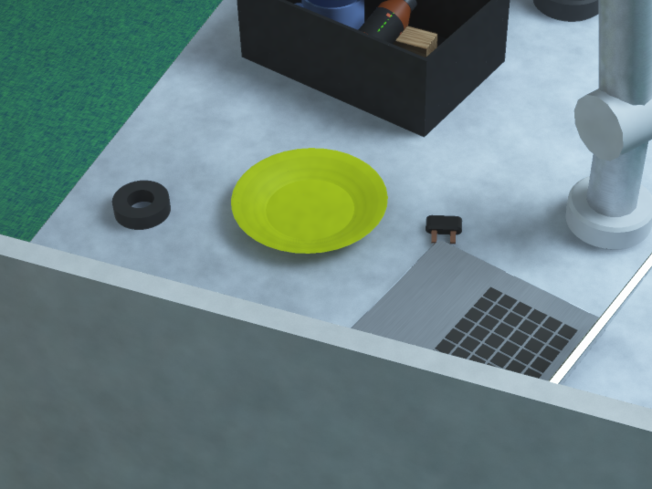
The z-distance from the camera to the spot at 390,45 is 159.4 cm.
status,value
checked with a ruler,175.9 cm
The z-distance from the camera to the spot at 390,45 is 175.9 cm.
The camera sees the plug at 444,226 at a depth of 167.1 cm.
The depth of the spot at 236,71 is 194.4 cm.
